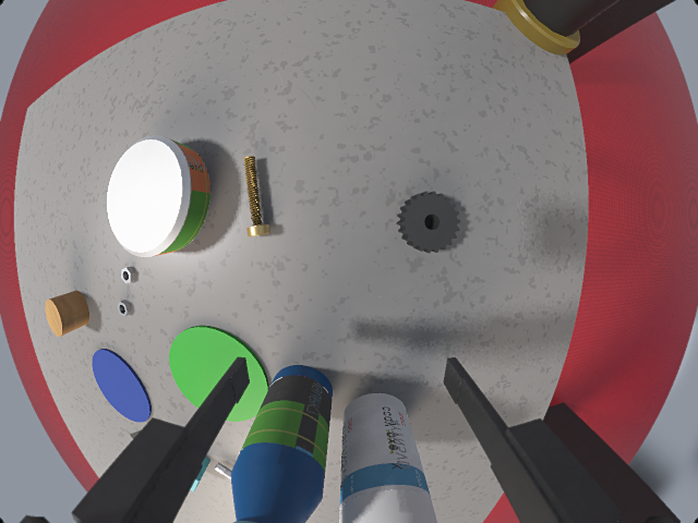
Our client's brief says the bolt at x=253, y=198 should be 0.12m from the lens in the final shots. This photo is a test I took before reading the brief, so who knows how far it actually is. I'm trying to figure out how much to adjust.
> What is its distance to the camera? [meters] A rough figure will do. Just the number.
0.16
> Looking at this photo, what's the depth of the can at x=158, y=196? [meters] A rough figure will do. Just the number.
0.14
